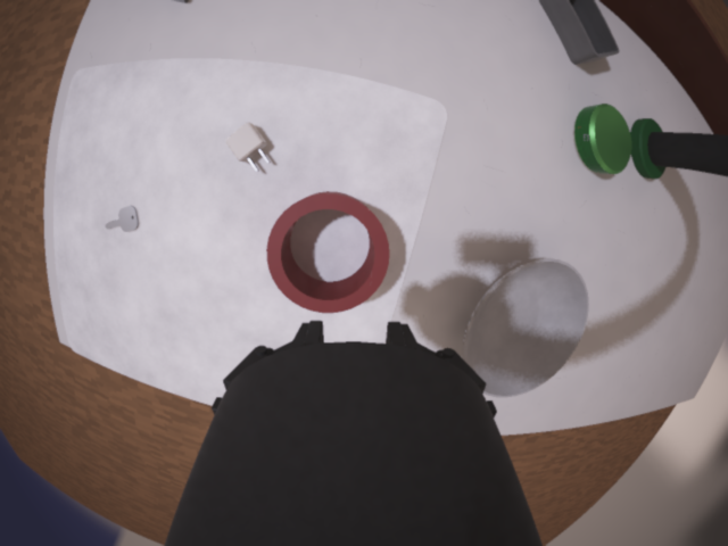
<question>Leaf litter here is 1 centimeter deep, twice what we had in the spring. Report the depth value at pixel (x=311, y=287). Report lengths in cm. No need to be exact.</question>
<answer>27 centimeters.</answer>
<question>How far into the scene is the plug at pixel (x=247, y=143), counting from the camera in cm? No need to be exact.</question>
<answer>23 centimeters.</answer>
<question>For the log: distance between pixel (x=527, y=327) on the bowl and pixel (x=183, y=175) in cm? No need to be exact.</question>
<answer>42 centimeters.</answer>
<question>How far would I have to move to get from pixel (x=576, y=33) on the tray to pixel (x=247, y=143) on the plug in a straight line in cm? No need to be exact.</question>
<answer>38 centimeters.</answer>
